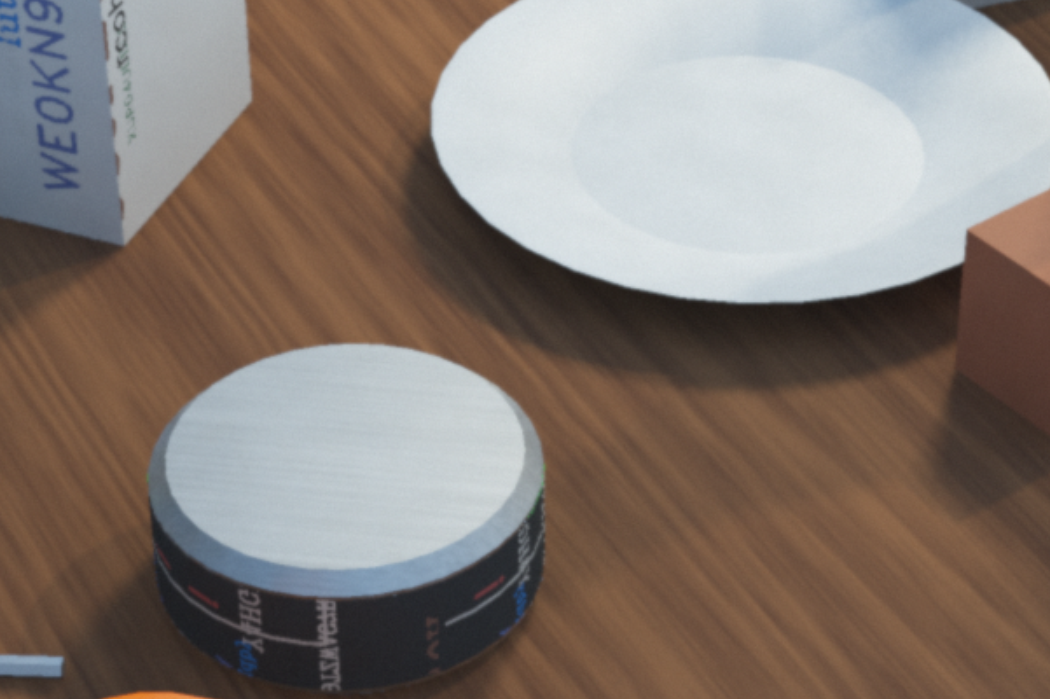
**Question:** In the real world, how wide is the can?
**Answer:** 83 millimeters.

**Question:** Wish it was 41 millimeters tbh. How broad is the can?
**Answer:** 83 millimeters.

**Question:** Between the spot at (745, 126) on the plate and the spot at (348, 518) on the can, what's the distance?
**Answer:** 218 millimeters.

